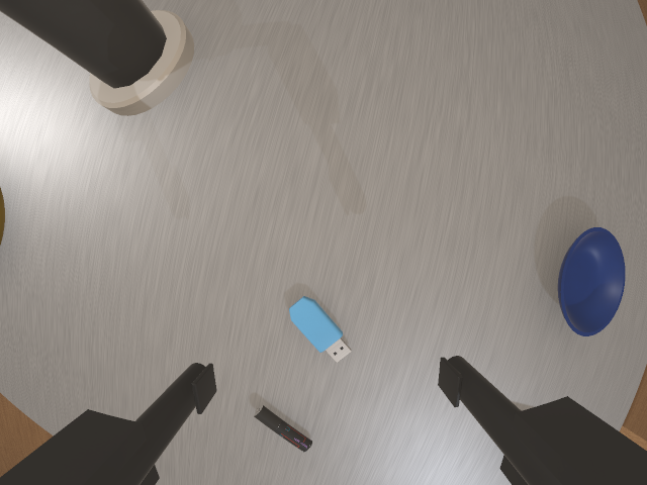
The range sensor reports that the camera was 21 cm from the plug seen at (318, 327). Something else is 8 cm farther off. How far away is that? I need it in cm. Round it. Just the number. 29
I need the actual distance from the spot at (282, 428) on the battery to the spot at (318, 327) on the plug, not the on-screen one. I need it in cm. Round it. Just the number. 9
